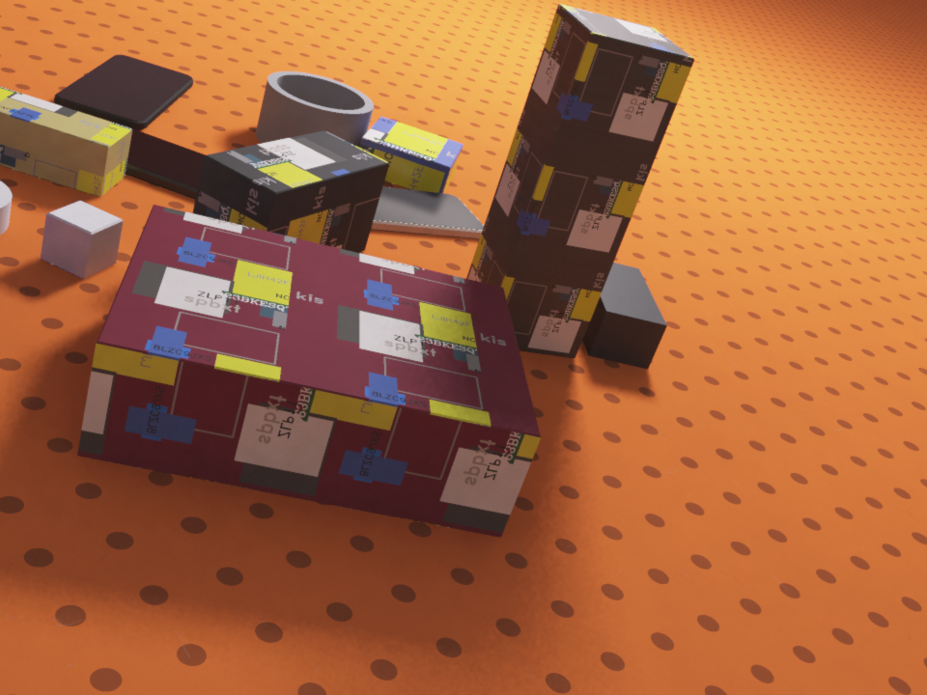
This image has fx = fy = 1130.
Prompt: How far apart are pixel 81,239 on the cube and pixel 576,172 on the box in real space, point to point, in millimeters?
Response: roughly 296 mm

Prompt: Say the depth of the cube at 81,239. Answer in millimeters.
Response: roughly 651 mm

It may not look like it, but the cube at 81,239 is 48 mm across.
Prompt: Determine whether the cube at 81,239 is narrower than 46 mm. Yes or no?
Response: no

